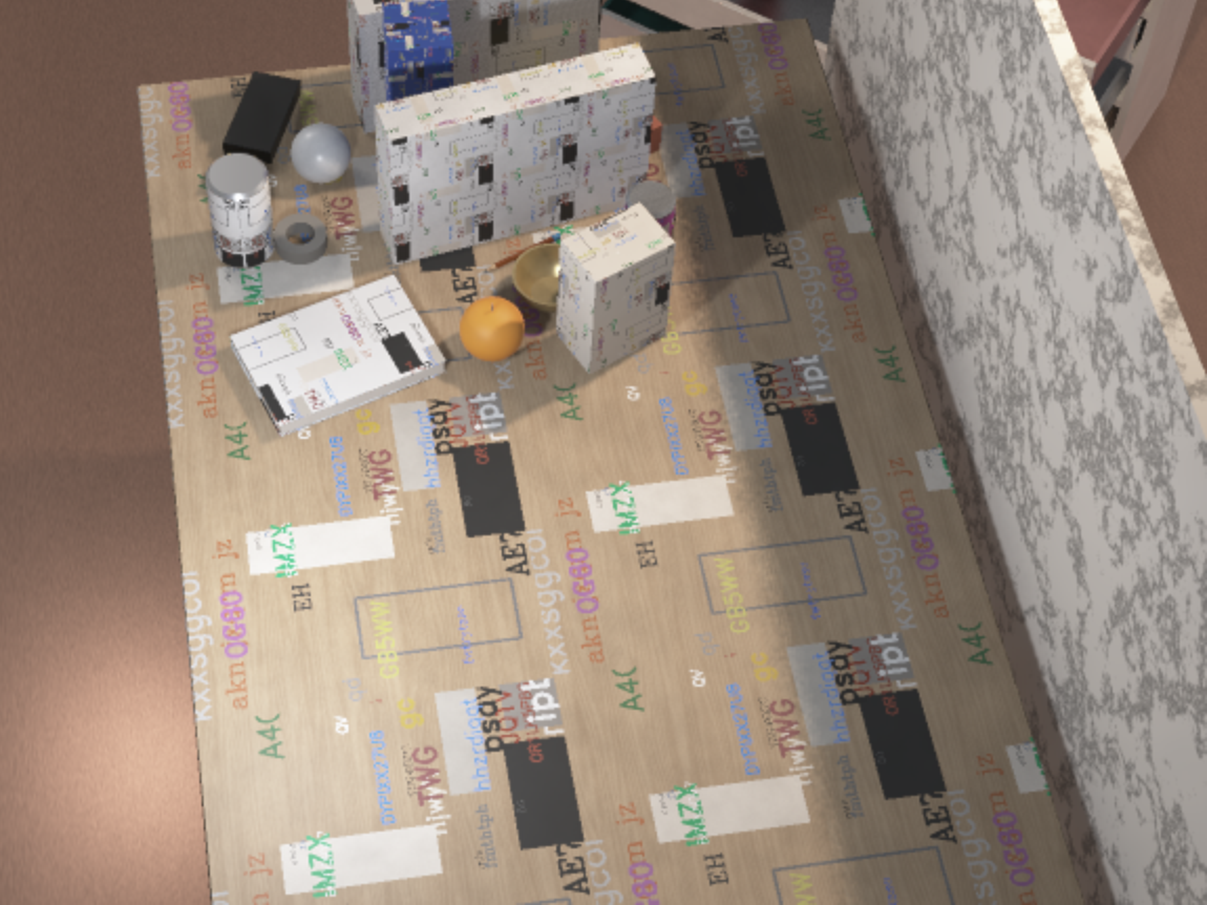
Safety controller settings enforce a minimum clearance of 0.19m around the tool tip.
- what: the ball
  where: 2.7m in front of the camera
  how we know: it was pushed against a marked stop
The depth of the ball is 2.7m.
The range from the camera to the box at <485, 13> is 2.7m.
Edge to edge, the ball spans 0.06m.
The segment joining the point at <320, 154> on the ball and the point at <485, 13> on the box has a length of 0.24m.
